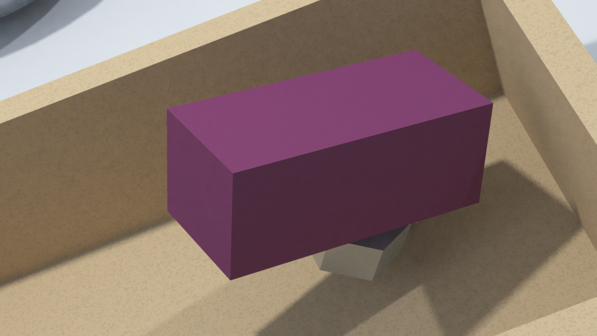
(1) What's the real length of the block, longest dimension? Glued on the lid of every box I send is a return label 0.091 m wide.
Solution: around 0.109 m
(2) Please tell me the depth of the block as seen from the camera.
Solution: around 0.393 m
